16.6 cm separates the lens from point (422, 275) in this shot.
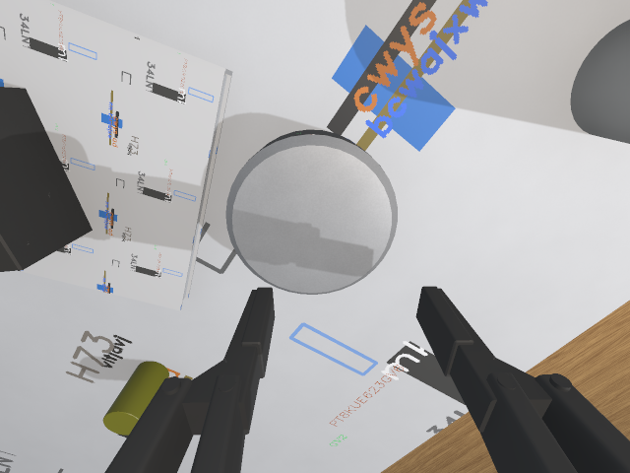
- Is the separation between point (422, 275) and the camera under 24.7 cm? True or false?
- true
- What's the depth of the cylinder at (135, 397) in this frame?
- 16.9 cm
